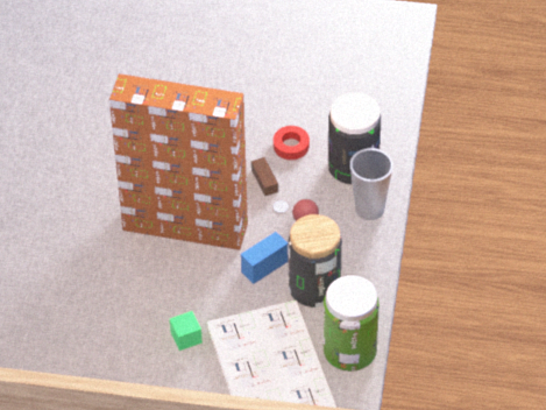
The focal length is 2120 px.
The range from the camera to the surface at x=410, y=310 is 436 centimetres.
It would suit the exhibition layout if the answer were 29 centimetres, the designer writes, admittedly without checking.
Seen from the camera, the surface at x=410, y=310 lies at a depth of 436 centimetres.
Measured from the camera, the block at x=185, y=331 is 320 centimetres away.
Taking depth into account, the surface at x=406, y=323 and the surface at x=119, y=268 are 115 centimetres apart.
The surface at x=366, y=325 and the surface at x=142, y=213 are 44 centimetres apart.
